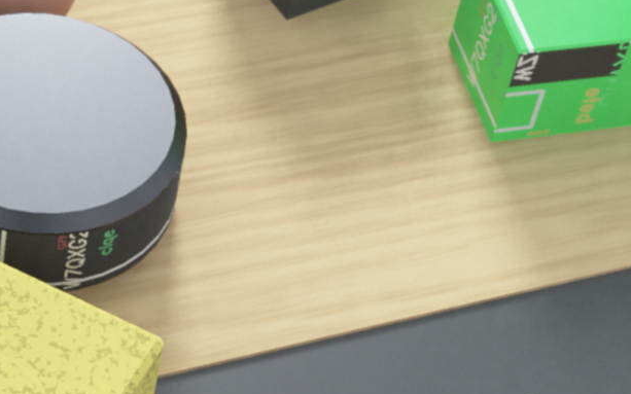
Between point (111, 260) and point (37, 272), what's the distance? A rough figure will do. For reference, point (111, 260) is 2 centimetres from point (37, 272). 2 centimetres.
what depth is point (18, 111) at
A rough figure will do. 63 centimetres.
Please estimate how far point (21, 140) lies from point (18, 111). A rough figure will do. 1 centimetre.
